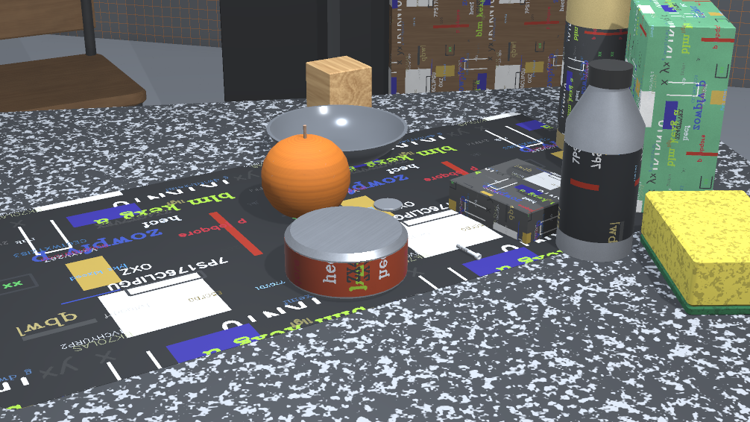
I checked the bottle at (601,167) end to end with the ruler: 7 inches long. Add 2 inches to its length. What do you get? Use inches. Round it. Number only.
9
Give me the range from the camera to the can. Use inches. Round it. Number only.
33
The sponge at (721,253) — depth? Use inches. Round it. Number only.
32
